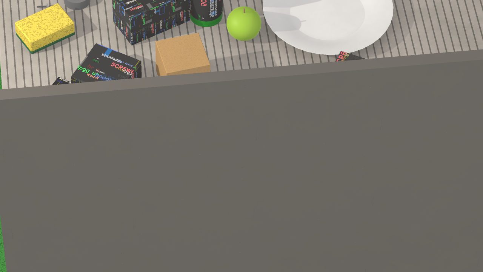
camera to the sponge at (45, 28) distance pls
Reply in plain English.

It's about 12.3ft away.

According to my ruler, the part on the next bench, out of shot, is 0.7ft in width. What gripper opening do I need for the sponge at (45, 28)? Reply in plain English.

It measures about 0.2ft.

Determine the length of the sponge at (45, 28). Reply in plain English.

It's 0.3ft long.

